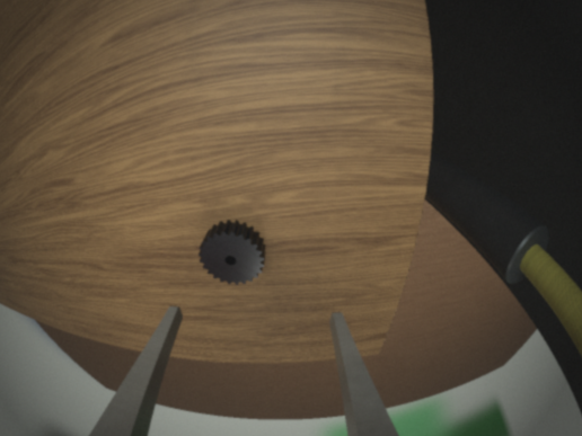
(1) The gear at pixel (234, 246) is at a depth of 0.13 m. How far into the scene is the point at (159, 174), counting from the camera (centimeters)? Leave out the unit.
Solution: 12.2
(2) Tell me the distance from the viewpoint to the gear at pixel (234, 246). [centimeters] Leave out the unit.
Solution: 13
